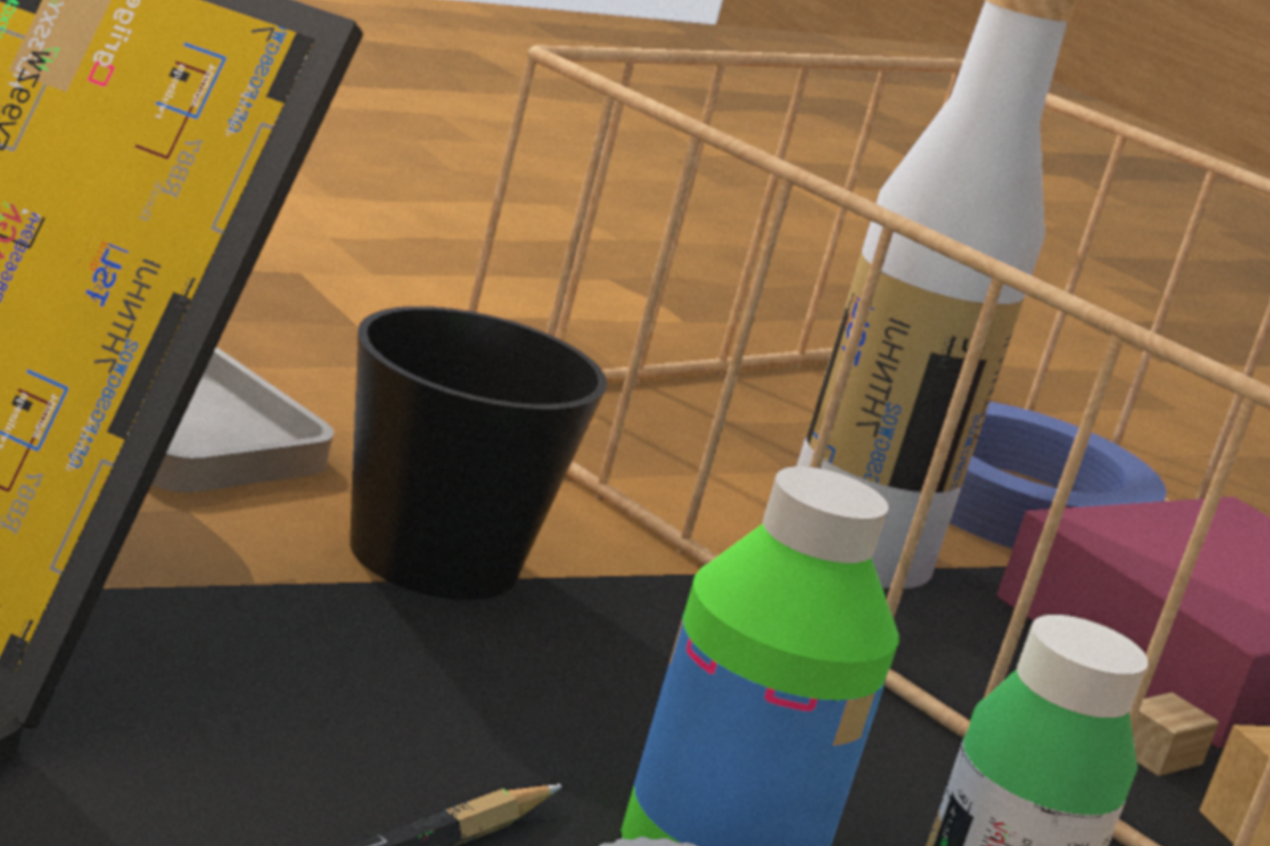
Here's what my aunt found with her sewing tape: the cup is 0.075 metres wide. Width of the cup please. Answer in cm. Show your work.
Real span = 7.5 cm (your figure)
Answer: 7.5 cm
